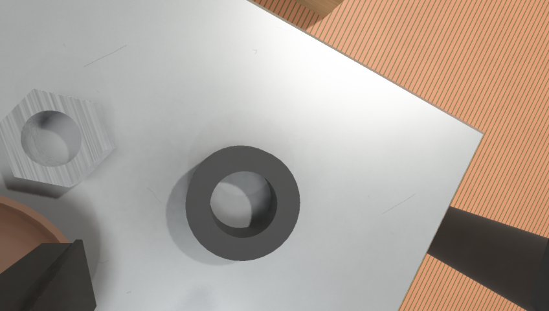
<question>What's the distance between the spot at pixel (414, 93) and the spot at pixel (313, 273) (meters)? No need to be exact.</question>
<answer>0.11</answer>
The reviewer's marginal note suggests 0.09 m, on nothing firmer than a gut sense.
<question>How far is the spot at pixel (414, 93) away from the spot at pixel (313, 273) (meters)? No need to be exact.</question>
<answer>0.11</answer>
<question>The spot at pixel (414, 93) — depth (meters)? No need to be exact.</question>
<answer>0.22</answer>
